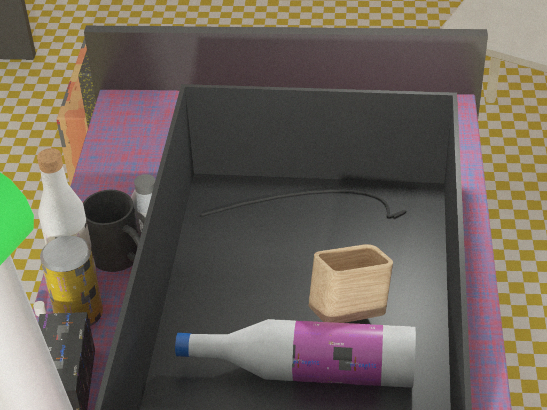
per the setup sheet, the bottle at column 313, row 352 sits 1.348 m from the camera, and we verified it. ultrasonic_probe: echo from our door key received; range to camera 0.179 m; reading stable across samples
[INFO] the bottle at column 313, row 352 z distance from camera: 1.348 m
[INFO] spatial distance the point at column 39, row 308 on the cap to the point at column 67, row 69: 2.003 m
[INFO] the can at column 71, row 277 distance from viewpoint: 1.407 m
